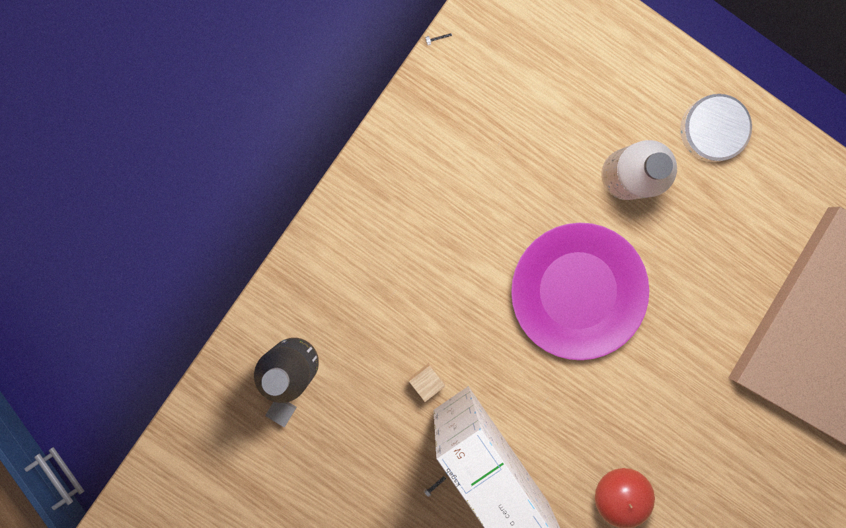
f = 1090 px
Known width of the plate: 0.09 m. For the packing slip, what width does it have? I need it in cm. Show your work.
True span = 9.0 cm (given)
So the width is 9.0 cm.
